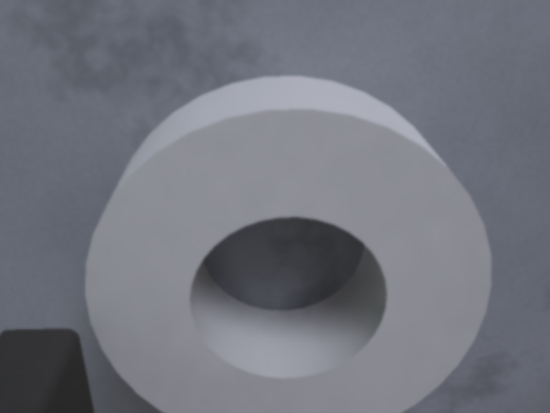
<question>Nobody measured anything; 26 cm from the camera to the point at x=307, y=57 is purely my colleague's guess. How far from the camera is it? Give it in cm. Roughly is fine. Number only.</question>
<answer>9</answer>
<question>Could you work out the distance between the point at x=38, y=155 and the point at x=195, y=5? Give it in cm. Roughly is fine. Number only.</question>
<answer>4</answer>
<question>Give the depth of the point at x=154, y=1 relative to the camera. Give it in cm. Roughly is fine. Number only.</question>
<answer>9</answer>
